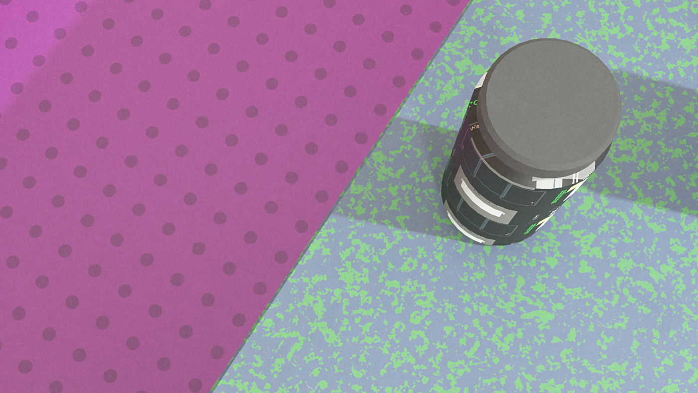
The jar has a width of 5.8 centimeters.
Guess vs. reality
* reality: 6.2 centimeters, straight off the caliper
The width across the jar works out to 6.2 centimeters.
